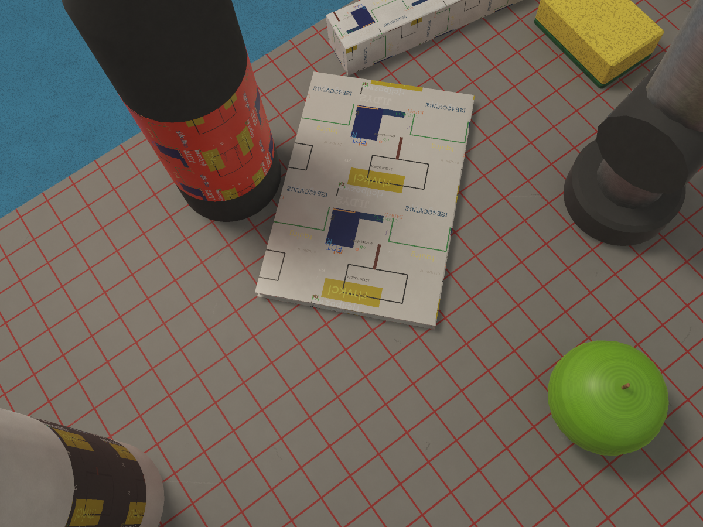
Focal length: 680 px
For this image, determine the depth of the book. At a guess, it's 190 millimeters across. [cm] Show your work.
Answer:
True size ~ 14.3 cm
Edges: (284, 182), (454, 212)
Apparent size = sqrt((454 - 284)**2 + (212 - 182)**2) = 173 px
Distance from the camera = focal length * true size / apparent size = 680 * 14.3 / 173 = 56.2 cm
